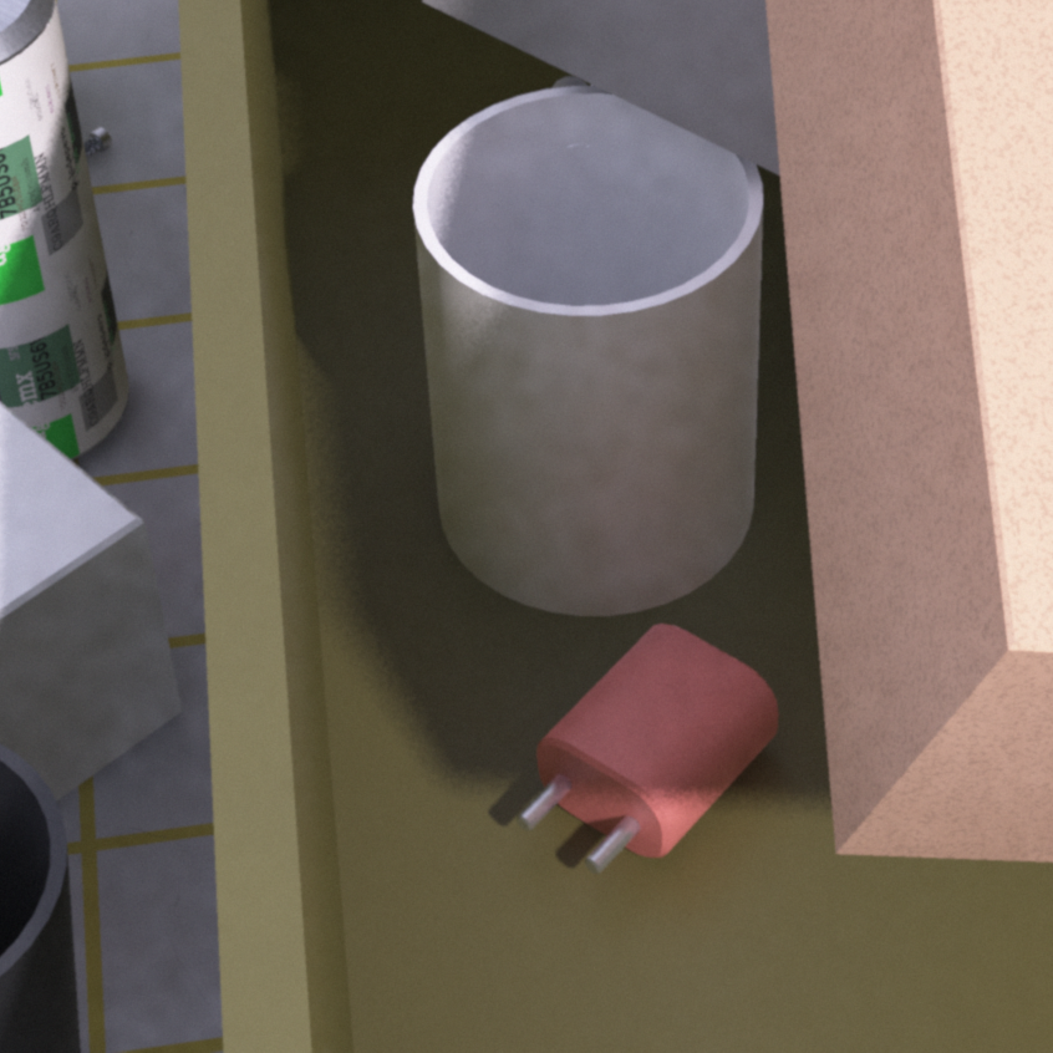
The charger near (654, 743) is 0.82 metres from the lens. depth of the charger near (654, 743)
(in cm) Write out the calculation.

Distance from the camera = 82.0 cm (as stated)
Answer: 82.0 cm
